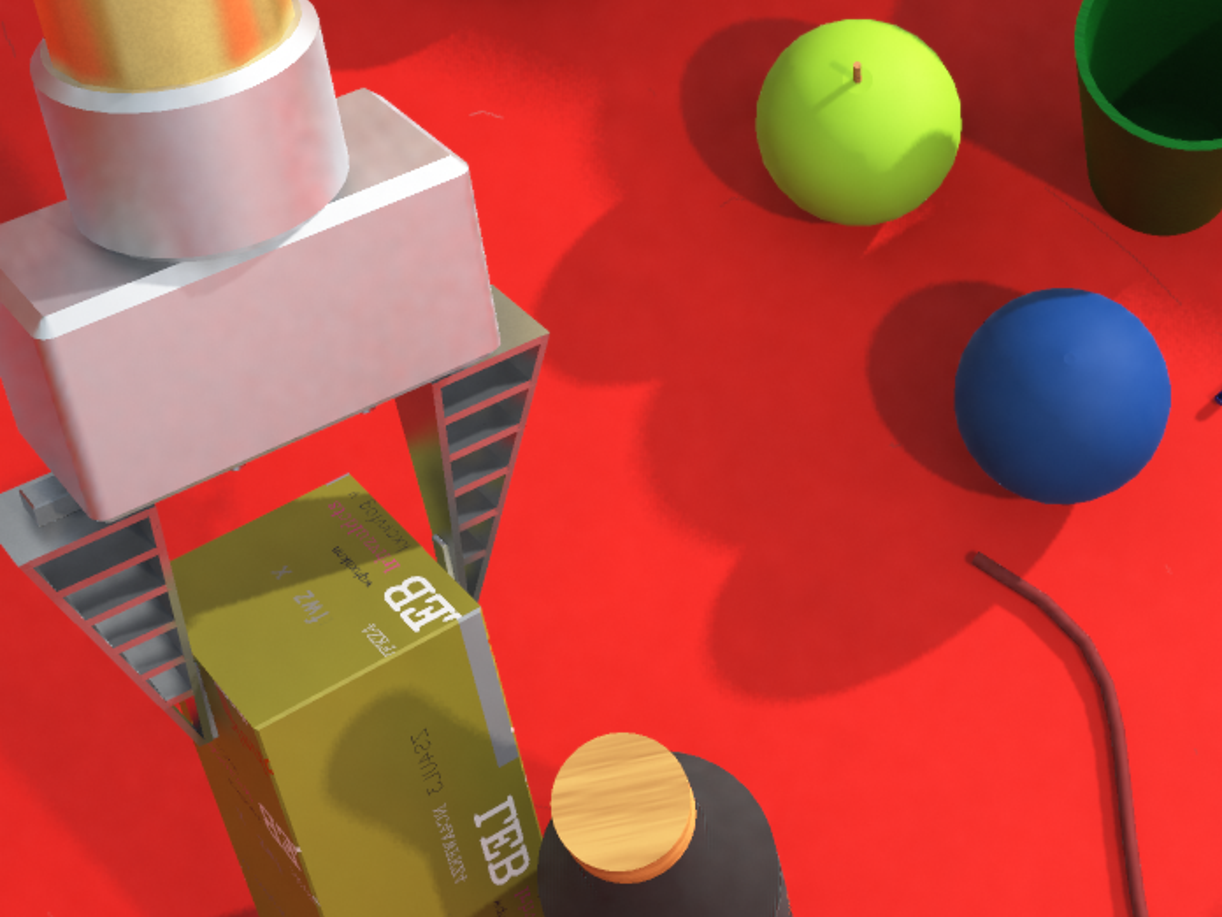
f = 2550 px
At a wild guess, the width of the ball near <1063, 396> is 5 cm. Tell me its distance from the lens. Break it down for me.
True span ≈ 6.4 cm
Endpoints: (956, 396), (1170, 396)
Span in pixels = 1170 - 956 = 214 px
Distance = focal length · true span / span in pixels = 2550 · 6.4 / 214 = 76.3 cm
